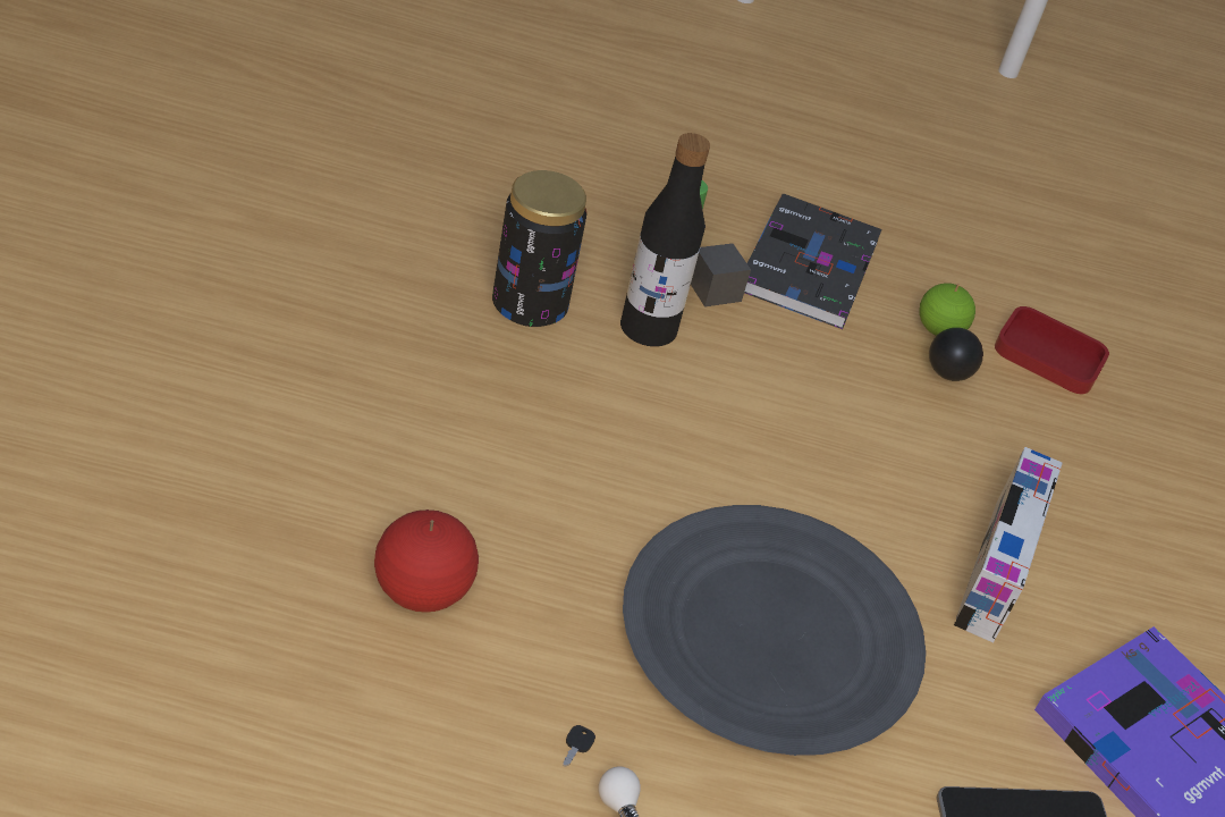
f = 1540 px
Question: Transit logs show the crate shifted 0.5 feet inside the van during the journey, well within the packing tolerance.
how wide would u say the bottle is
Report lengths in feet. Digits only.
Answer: 0.2

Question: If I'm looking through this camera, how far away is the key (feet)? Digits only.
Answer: 4

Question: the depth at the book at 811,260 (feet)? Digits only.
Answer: 5.6

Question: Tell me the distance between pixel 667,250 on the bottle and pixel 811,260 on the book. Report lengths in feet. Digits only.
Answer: 0.9

